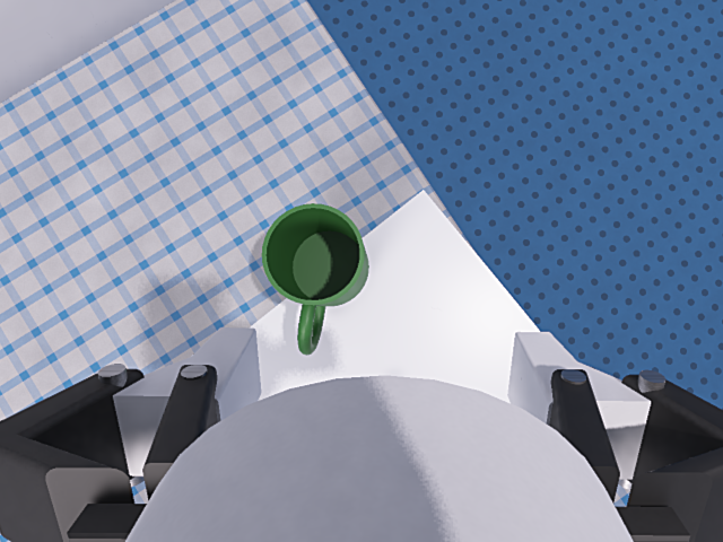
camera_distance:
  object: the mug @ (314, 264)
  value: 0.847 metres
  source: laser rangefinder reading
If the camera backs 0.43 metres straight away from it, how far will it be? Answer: 1.277 metres
